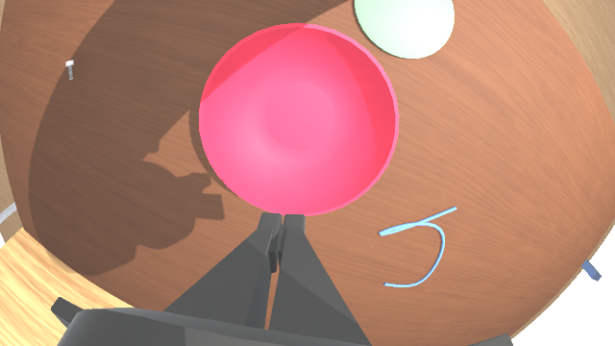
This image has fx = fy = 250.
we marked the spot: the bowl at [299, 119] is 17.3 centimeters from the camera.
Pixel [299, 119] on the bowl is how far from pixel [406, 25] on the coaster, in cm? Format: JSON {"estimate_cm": 10.2}
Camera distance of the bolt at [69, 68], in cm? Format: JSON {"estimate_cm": 14.6}
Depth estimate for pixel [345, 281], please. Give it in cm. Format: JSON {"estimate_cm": 25}
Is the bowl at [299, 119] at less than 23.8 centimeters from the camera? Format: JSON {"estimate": true}
